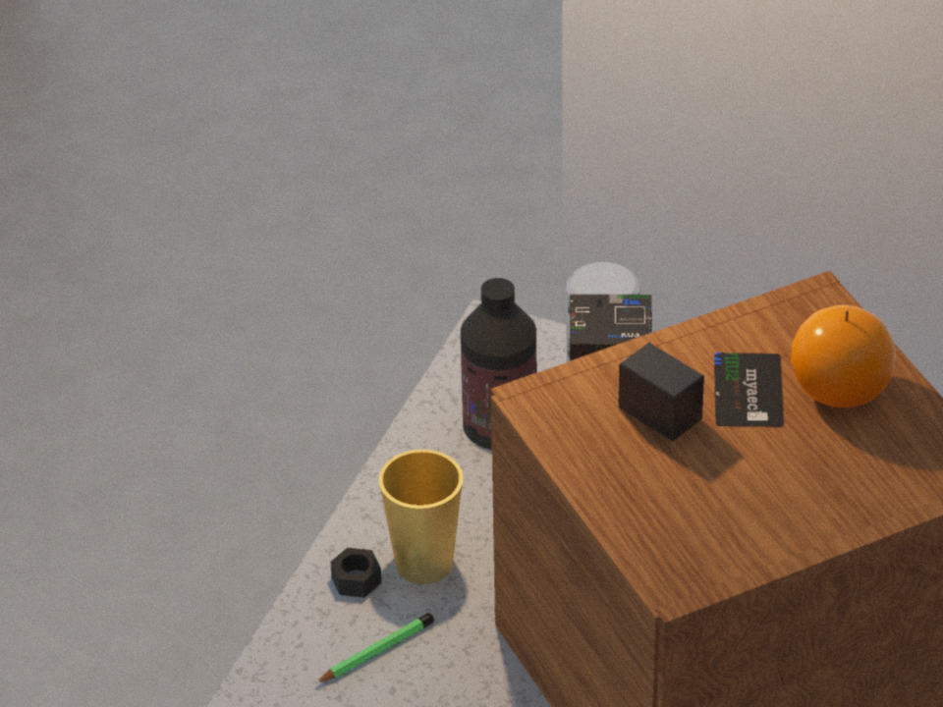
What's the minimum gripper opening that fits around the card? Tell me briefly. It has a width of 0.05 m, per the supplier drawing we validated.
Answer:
The card measures 0.05 m across.
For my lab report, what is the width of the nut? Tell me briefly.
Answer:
Edge to edge, the nut spans 0.04 m.
